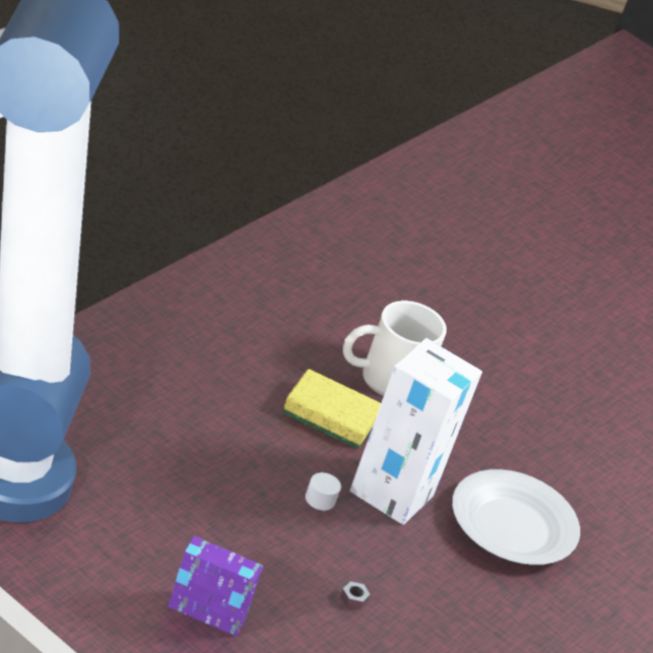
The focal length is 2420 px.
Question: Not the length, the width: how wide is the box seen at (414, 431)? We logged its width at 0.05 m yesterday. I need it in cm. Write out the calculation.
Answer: Physical size ≈ 5.0 cm, as given
Answer: 5.0 cm
